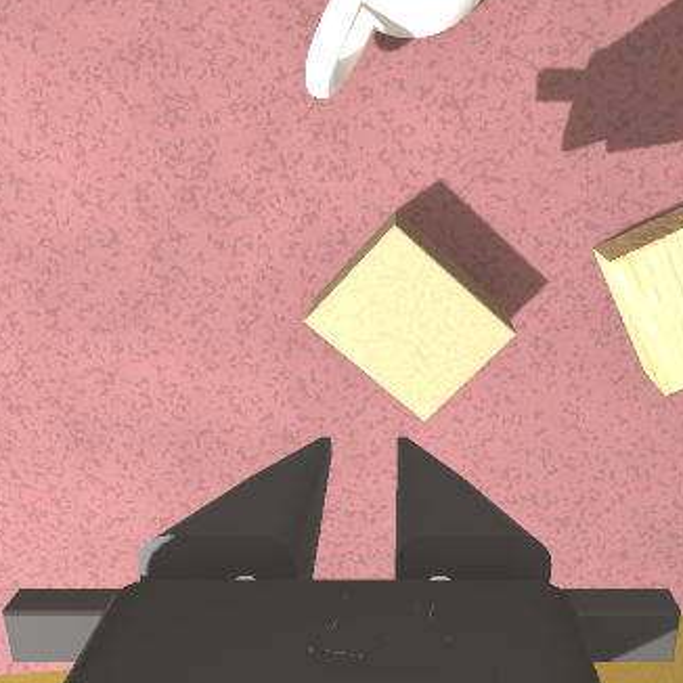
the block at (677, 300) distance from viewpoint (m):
0.28
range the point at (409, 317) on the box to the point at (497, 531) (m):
0.18
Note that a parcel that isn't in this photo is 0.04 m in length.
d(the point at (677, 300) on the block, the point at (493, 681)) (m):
0.24
